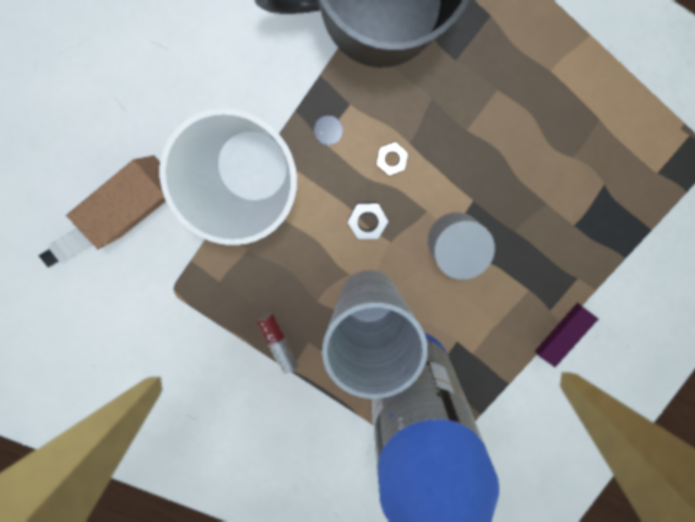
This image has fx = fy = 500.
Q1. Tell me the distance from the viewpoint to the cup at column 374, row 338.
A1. 381mm

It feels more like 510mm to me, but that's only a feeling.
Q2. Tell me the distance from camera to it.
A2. 381mm

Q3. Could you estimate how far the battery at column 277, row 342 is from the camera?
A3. 400mm

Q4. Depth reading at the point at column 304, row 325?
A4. 411mm

